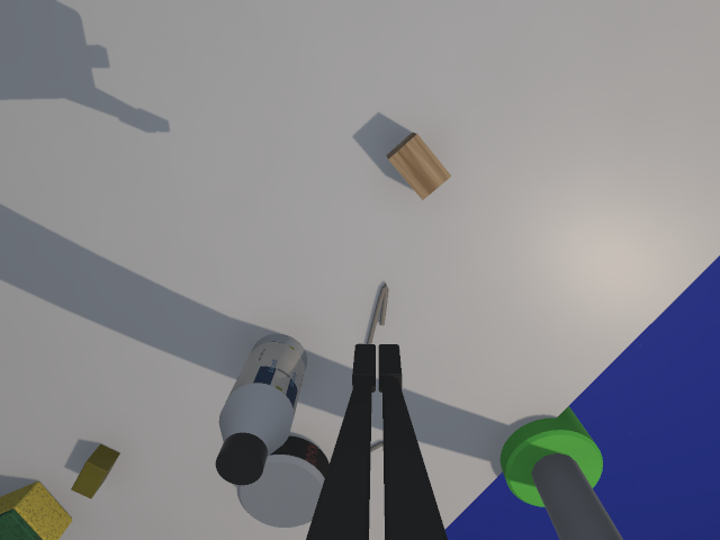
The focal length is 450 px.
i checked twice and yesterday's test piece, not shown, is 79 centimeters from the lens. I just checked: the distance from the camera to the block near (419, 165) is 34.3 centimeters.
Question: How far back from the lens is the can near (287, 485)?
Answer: The can near (287, 485) has a depth from the camera of 44.9 centimeters.

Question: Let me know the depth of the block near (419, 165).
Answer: The depth of the block near (419, 165) is 34.3 centimeters.

